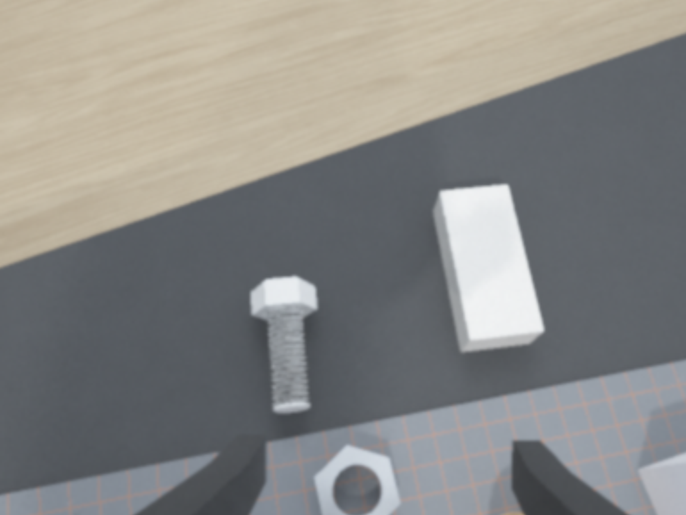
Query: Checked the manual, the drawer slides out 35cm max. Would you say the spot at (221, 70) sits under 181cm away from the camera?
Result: yes
